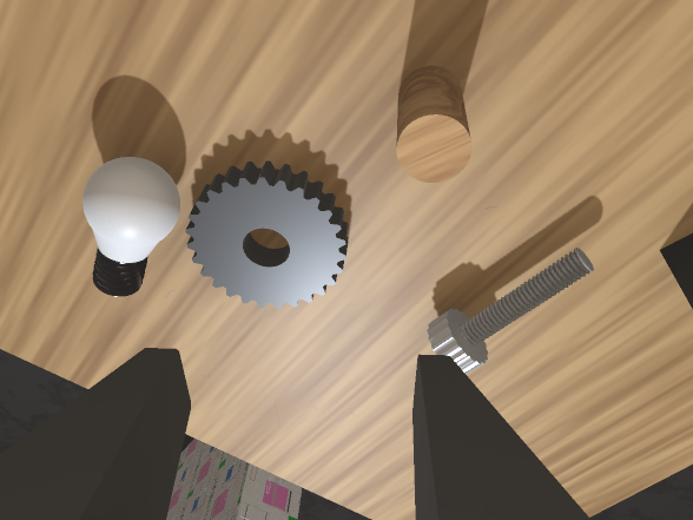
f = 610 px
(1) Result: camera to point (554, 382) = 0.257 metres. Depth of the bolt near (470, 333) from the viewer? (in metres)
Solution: 0.224 metres
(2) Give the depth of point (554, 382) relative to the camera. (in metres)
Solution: 0.257 metres
